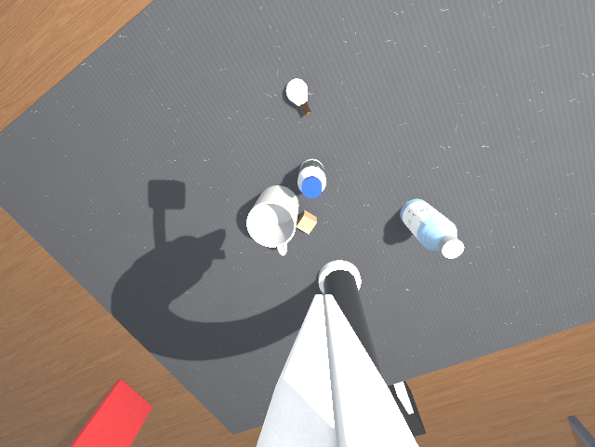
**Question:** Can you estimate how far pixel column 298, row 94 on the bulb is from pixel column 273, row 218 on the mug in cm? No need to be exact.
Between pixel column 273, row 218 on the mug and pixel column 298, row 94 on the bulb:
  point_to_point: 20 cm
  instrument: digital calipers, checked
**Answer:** 20

